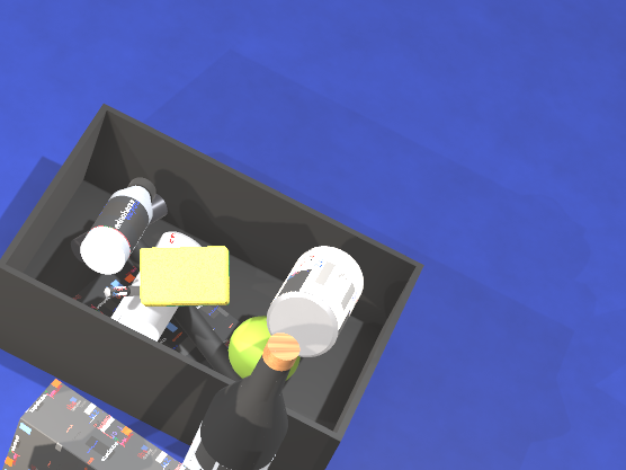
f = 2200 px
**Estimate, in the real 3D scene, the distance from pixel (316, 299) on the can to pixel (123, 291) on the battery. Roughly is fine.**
0.2 meters

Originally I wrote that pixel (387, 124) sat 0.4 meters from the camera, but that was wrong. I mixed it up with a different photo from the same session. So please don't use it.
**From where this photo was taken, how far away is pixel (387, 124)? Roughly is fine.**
2.6 meters

